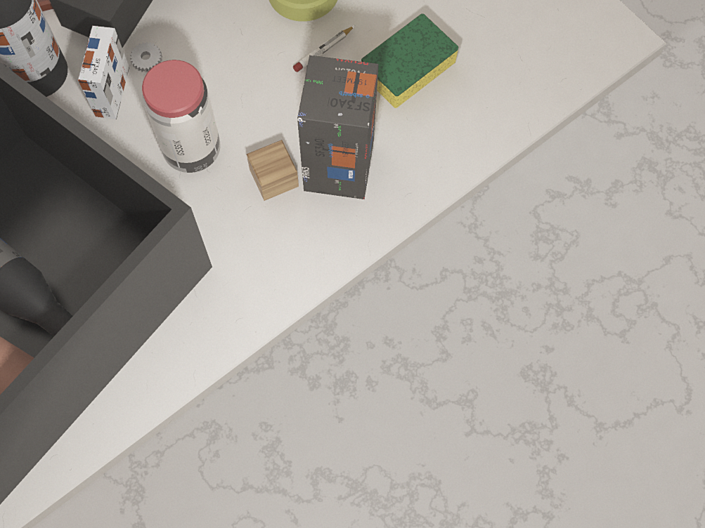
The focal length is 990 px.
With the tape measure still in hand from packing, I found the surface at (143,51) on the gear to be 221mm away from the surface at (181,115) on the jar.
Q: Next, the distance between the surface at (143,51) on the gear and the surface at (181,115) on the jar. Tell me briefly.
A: That's given as 221mm.
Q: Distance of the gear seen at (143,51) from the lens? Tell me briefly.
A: Depth: 1220mm.
